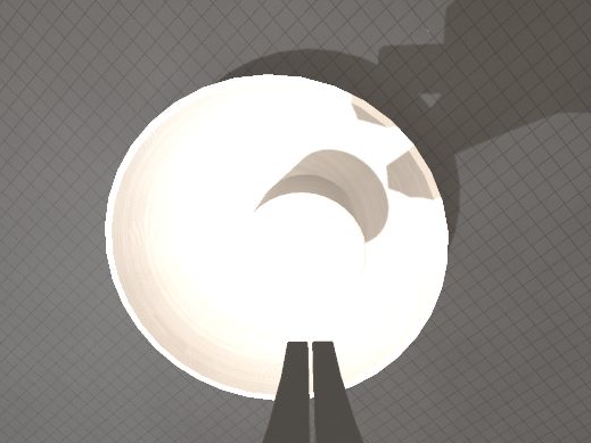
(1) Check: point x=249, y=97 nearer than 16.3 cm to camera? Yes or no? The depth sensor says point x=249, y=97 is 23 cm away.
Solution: No.
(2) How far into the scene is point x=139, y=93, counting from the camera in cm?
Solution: 27.3 cm.
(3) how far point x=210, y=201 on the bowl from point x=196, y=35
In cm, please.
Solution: 11.3 cm.
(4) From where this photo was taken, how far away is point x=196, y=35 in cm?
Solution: 26 cm.
